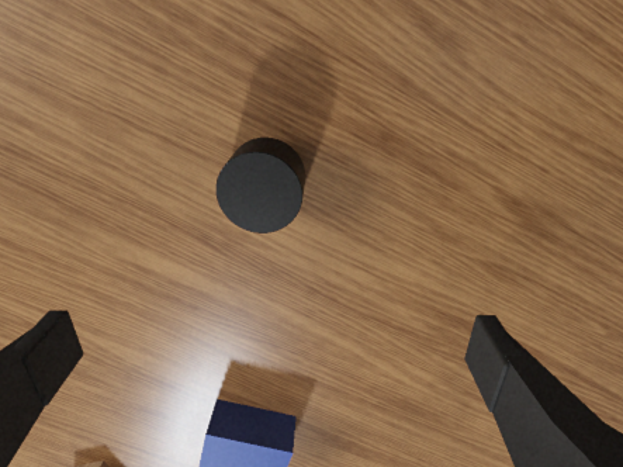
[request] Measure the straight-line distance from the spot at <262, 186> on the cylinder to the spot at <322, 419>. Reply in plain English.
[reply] The straight-line distance between the spot at <262, 186> on the cylinder and the spot at <322, 419> is 18.5 cm.
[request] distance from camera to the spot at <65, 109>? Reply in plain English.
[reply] The depth of the spot at <65, 109> is 17 cm.
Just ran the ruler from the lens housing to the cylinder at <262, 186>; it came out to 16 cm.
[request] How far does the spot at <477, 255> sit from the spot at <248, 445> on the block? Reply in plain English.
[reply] The vector from the spot at <248, 445> on the block to the spot at <477, 255> has a length of 18.2 cm.
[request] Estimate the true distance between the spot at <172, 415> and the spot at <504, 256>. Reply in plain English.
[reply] The direct distance between the spot at <172, 415> and the spot at <504, 256> works out to 24.5 cm.
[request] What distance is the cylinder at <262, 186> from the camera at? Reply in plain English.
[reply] In camera coordinates, the cylinder at <262, 186> has a depth of 16 cm.
